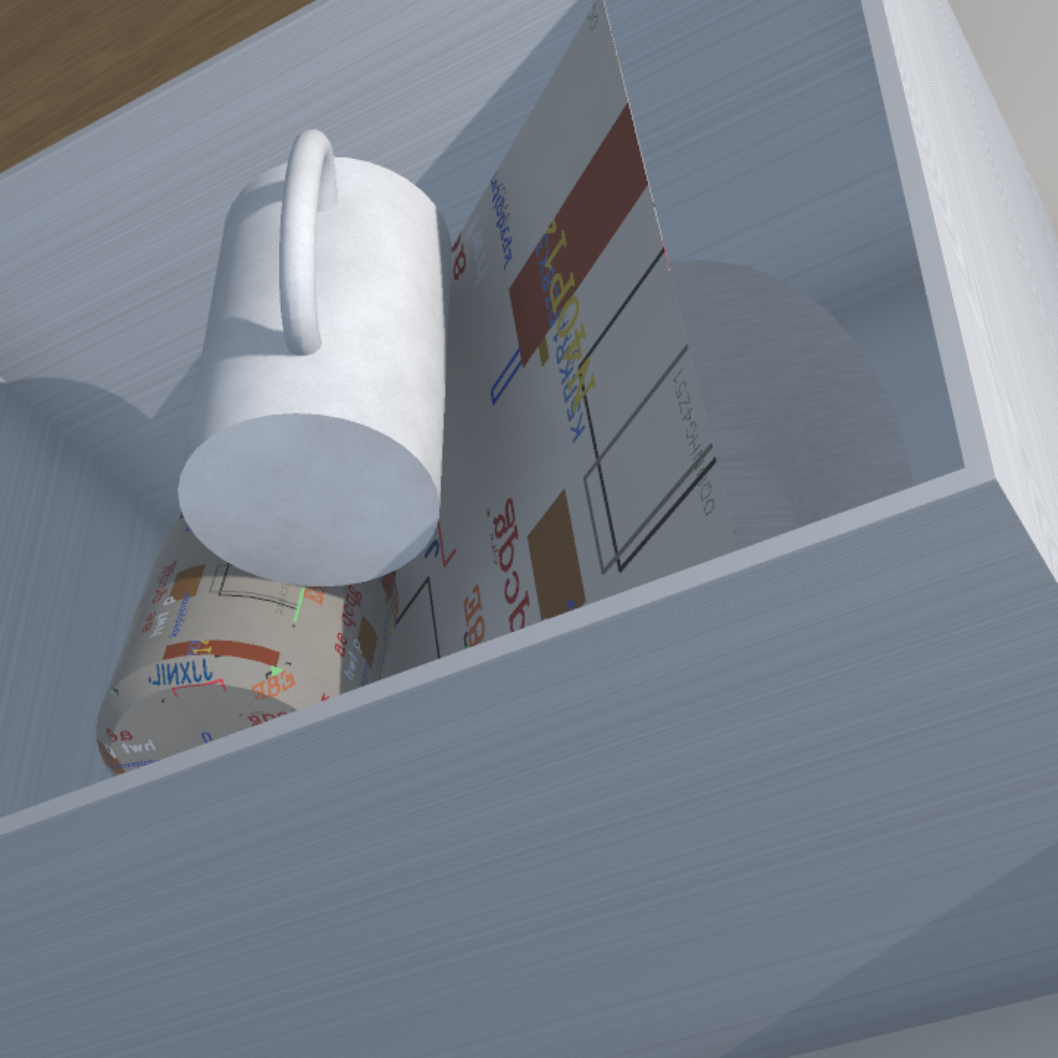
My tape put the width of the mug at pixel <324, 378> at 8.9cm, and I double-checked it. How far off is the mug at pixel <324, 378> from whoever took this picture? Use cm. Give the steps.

True size ≈ 8.9 cm, as given
Endpoints: (204, 339), (444, 381)
Size in pixels = √((444 − 204)² + (381 − 339)²) = 244 px
Focal length ≈ 1780 px
Distance from the camera = focal length × true size / size in pixels = 1780 × 8.9 / 244 = 64.9 cm
